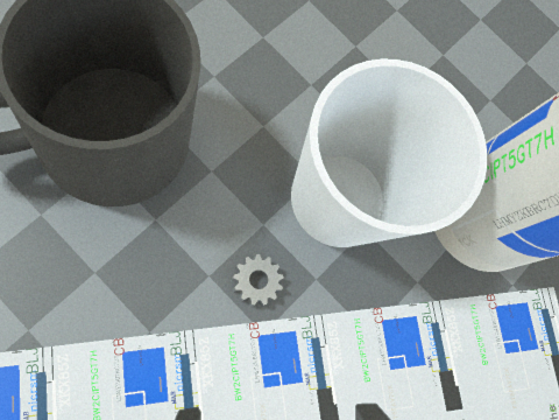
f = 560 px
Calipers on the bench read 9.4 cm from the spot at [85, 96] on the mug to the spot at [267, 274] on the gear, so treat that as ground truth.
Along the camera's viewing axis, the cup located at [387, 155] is 20.9 cm out.
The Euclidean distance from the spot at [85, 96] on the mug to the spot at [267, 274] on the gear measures 9.4 cm.
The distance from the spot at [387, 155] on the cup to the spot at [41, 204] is 12.6 cm.
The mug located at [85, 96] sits 20.5 cm from the camera.
